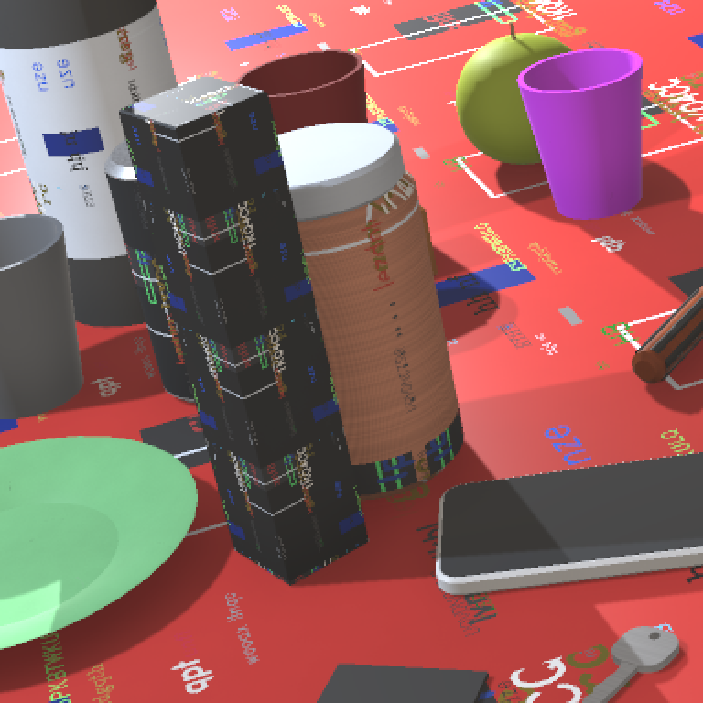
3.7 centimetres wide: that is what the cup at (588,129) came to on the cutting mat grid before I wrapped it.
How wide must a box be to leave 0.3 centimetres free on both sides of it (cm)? 4.3 centimetres
